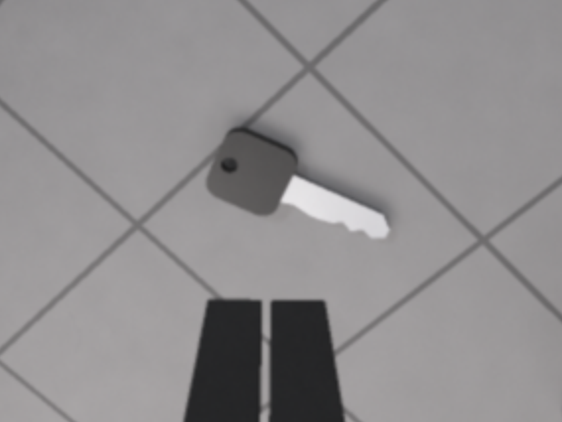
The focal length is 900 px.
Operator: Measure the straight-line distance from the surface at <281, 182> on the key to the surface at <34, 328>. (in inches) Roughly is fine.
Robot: 3 inches
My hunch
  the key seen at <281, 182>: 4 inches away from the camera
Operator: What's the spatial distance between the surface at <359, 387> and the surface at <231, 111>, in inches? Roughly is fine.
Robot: 3 inches
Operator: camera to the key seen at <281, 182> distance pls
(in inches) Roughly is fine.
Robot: 8 inches
